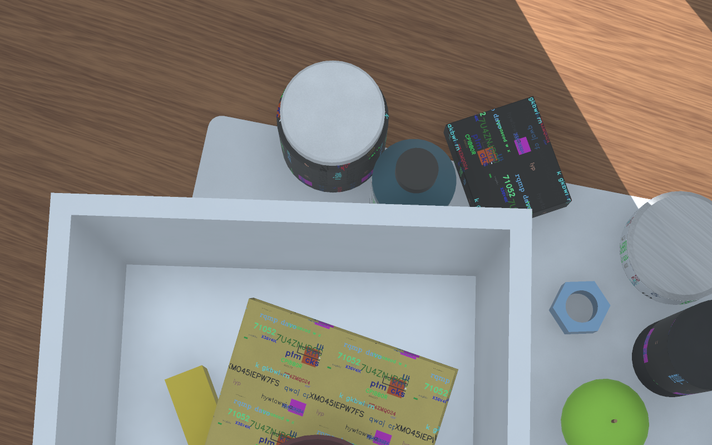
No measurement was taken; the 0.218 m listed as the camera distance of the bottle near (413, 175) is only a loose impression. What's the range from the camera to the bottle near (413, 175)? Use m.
0.934
